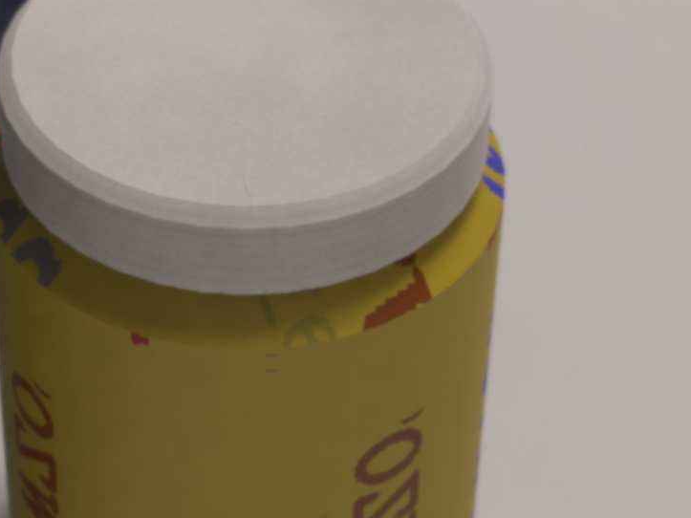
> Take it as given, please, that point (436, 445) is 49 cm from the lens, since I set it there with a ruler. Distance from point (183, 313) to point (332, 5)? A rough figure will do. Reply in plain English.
Straight line: 7 cm.
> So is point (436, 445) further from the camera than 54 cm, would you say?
no
